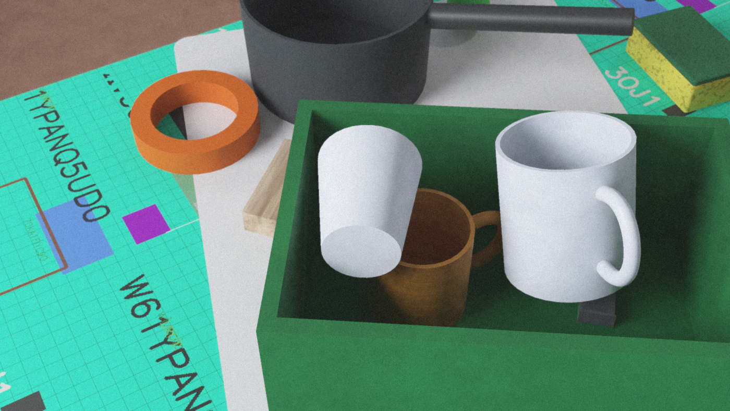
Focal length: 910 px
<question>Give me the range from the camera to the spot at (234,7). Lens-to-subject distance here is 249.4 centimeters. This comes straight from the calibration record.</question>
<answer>Based on your figure, 249.4 centimeters.</answer>
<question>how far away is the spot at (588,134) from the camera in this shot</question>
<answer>It's 62.4 centimeters away.</answer>
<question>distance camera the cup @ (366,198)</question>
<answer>The depth is 54.9 centimeters.</answer>
